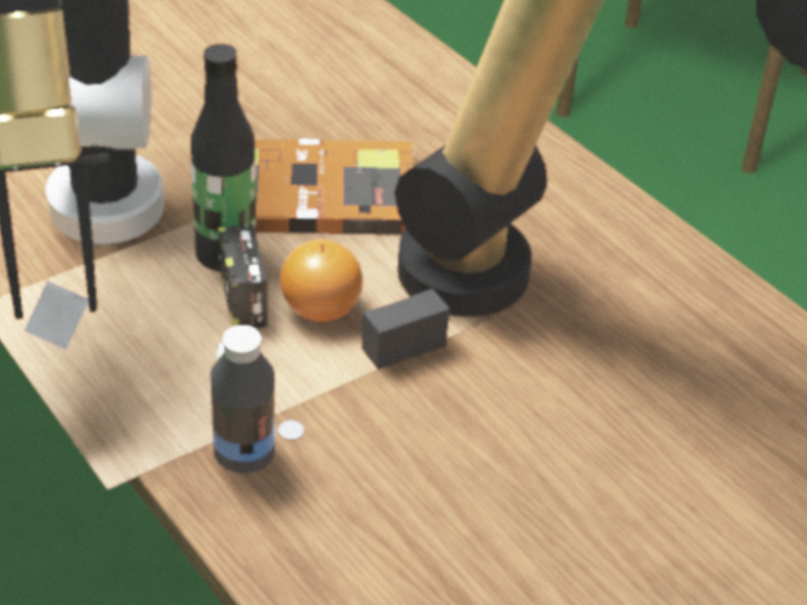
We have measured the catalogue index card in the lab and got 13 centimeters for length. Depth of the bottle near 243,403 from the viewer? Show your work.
Real span ≈ 5.1 cm
Endpoints: (211, 400), (274, 400)
Apparent span = 274 − 211 = 63 px
Focal length ≈ 1630 px
Depth = focal length × real span / apparent span = 1630 × 5.1 / 63 = 132.0 cm
